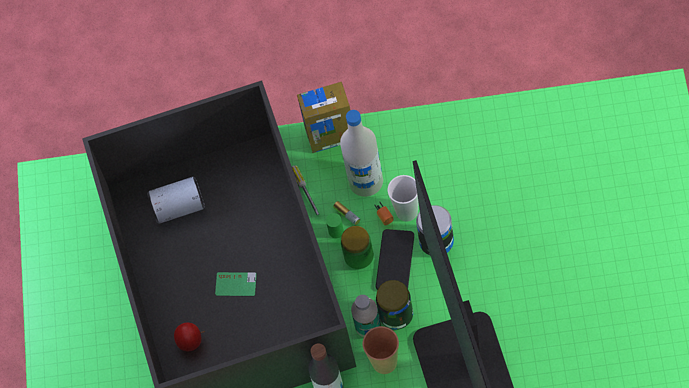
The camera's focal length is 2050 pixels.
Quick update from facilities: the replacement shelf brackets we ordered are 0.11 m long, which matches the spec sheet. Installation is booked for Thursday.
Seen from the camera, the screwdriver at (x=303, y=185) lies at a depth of 4.47 m.
